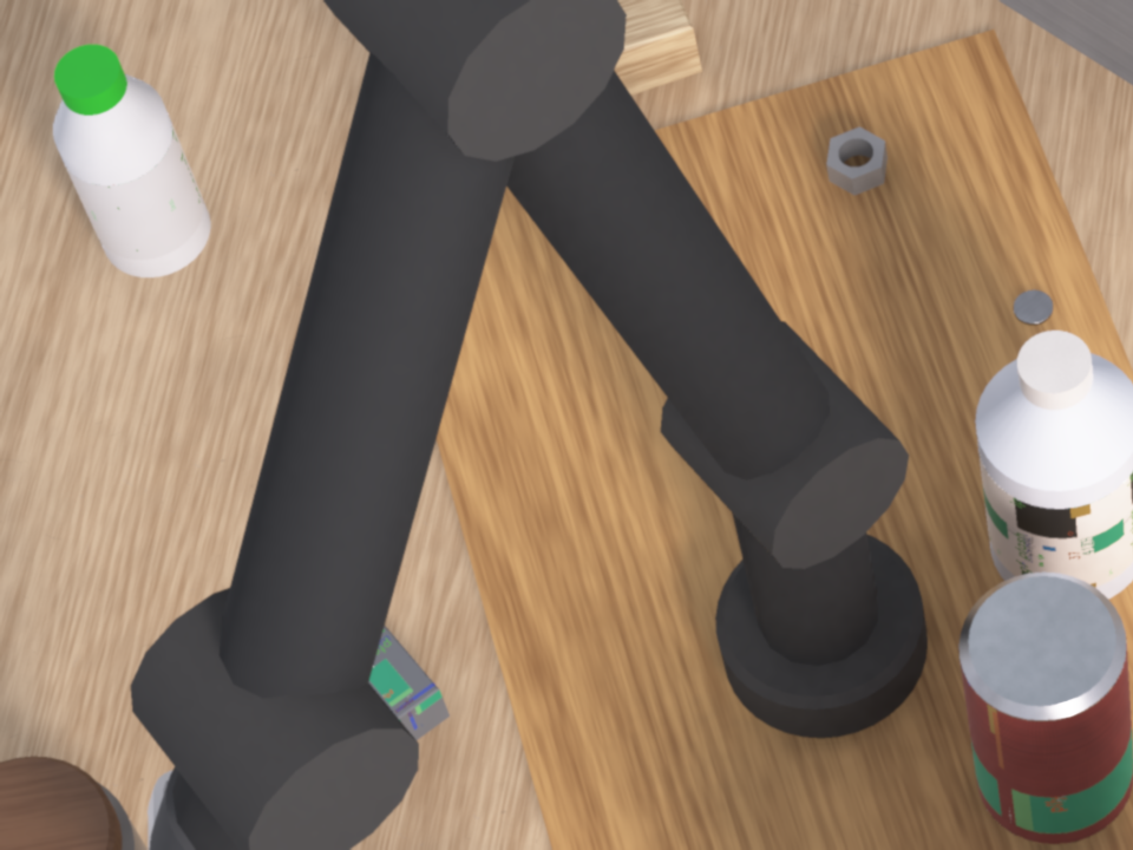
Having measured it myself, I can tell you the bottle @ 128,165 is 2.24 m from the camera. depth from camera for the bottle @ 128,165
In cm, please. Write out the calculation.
Depth = 224.0 cm (your figure)
There's nothing to calculate: the depth is 224.0 cm.
